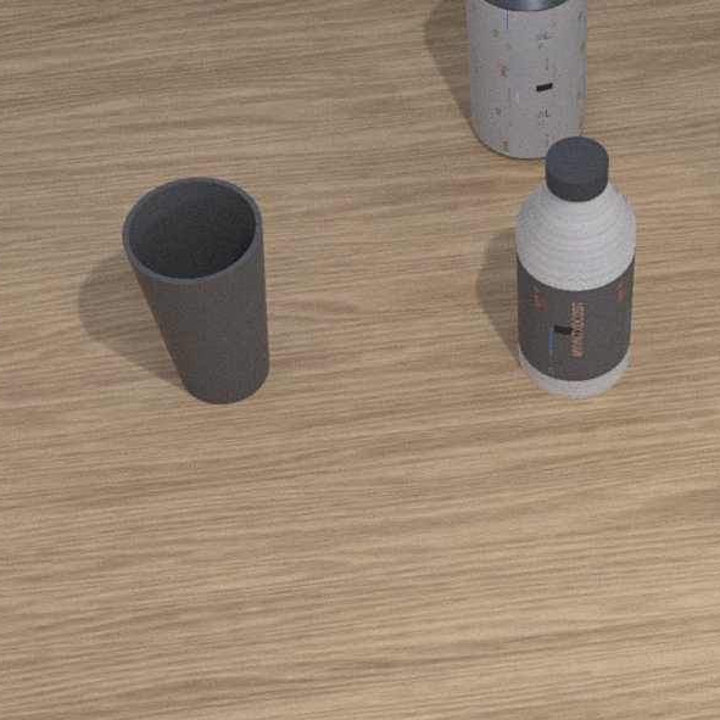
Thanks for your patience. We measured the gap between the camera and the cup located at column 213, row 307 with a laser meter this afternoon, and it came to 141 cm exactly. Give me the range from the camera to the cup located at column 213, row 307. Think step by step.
Distance from the camera ≈ 141.0 cm (given)
No estimate is needed, so the answer is 141.0 cm.
